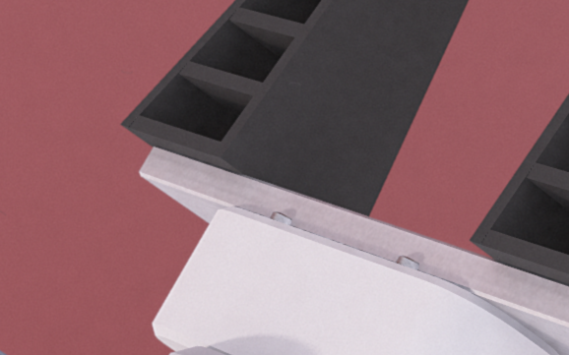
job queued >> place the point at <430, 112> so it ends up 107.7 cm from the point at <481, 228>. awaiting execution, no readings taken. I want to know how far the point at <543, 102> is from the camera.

134.8 cm.

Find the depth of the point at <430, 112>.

135 cm.

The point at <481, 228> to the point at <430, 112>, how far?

88.7 cm.

